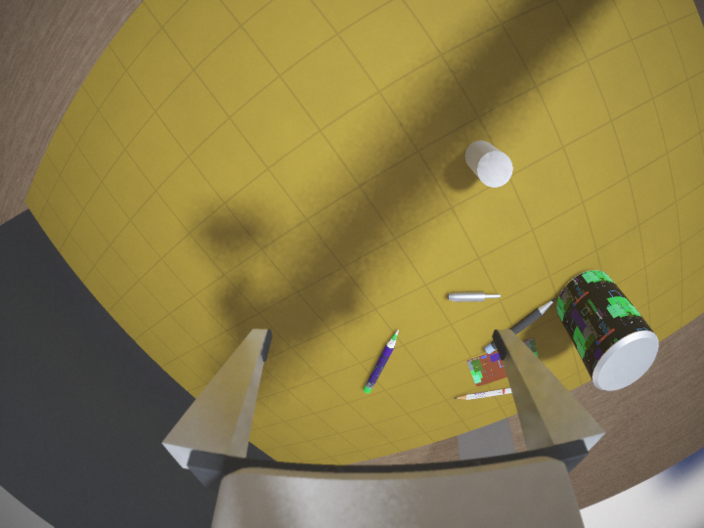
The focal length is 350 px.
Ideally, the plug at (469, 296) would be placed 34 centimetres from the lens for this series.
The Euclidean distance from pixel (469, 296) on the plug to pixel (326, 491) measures 29.2 centimetres.
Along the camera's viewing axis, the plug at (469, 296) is 32.9 centimetres out.
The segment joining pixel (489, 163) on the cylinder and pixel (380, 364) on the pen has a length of 25.3 centimetres.
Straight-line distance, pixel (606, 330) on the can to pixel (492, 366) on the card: 16.8 centimetres.
